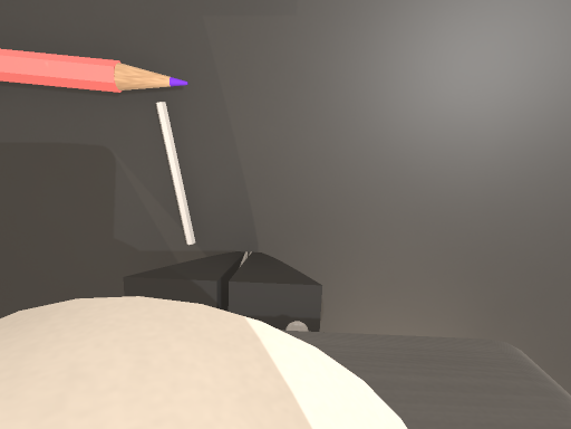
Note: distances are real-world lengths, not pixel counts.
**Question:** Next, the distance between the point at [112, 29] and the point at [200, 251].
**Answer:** 8 cm

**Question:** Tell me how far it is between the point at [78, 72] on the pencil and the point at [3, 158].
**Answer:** 4.5 cm

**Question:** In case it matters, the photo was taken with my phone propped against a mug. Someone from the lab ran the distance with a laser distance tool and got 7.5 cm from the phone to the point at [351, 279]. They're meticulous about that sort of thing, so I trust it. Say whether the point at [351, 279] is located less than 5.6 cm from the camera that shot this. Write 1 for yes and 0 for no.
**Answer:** 0

